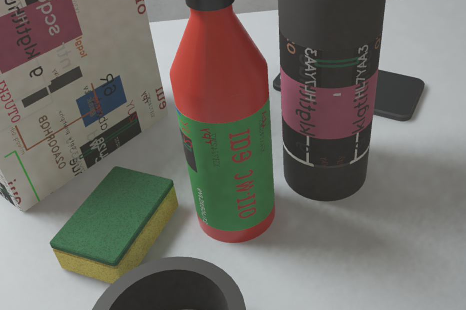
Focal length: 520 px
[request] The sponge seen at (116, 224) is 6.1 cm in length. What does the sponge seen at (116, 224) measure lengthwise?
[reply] 6.1 cm
